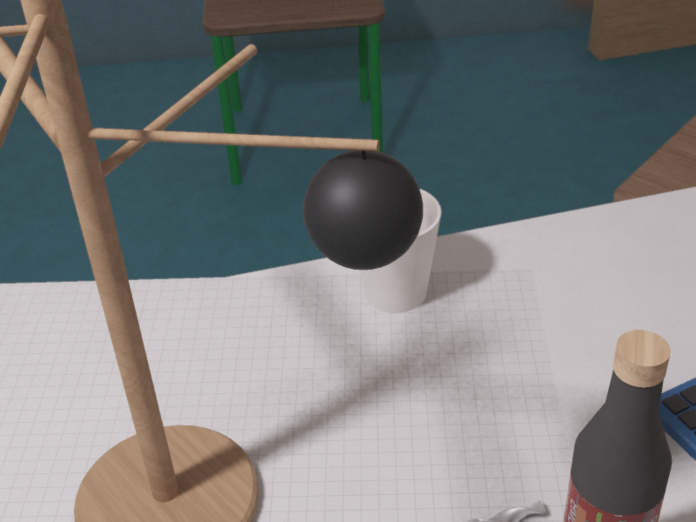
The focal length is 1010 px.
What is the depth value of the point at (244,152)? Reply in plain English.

The depth is 279.8 centimeters.

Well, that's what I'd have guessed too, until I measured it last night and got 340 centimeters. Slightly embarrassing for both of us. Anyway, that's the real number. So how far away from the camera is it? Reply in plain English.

The answer is 340 centimeters.

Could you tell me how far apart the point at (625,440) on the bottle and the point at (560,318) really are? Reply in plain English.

Straight line: 41.3 centimeters.

